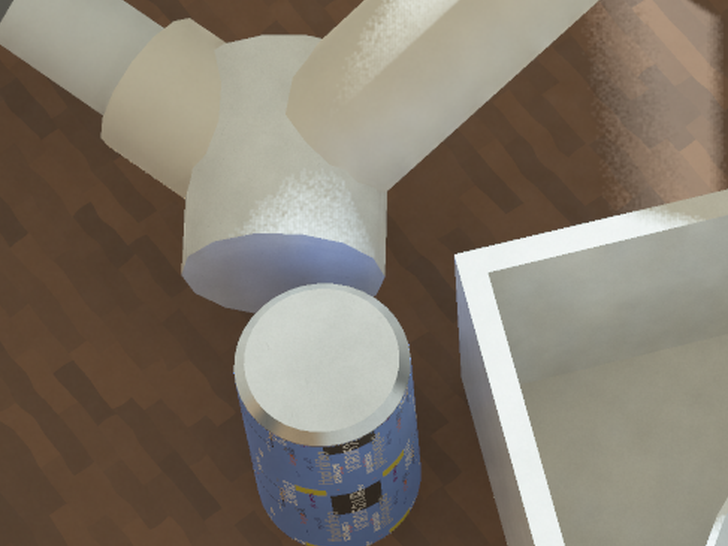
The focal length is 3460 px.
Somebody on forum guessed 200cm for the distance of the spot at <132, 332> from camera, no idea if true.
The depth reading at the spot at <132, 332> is 144cm.
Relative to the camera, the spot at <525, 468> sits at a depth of 127cm.
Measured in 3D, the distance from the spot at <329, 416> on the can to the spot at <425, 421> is 13cm.
